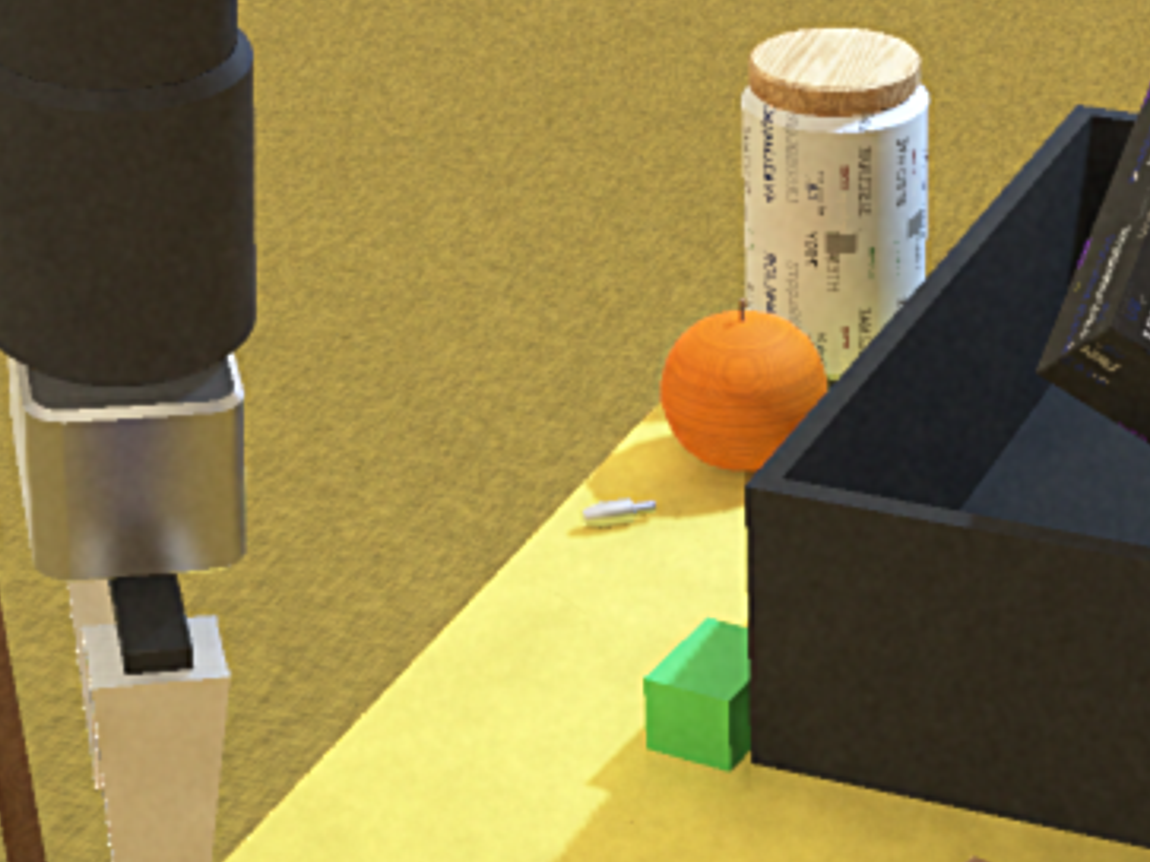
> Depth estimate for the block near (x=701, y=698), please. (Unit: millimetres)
About 1112 mm.
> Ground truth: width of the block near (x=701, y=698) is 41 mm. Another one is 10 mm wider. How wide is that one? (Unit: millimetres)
51 mm.
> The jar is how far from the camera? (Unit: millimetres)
About 1353 mm.
